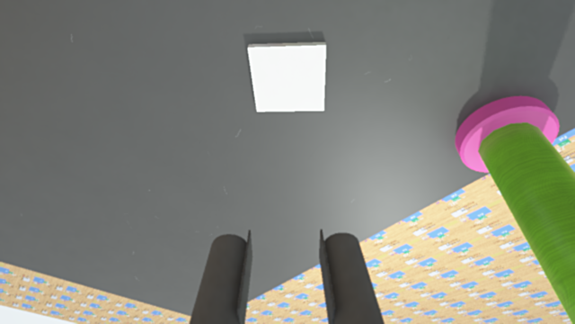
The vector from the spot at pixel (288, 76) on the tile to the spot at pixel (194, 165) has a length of 7 in.
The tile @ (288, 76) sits 12 in from the camera.
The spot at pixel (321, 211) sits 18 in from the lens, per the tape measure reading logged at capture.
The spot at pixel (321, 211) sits 18 in from the camera.
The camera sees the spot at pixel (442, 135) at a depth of 14 in.
